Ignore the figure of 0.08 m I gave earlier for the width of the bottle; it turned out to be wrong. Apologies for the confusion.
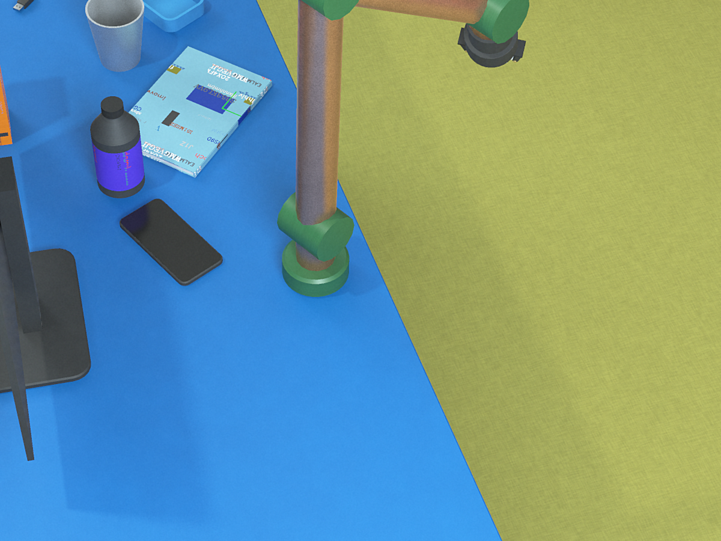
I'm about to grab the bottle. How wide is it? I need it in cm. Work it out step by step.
Depth ≈ 242.9 cm
Edge pixels: (93, 150), (141, 144)
Size in the image = √((141 − 93)² + (150 − 144)²) = 48 px
Focal length ≈ 1800 px
True size = depth × size in the image / focal length = 242.9 × 48 / 1800 = 6.5 cm
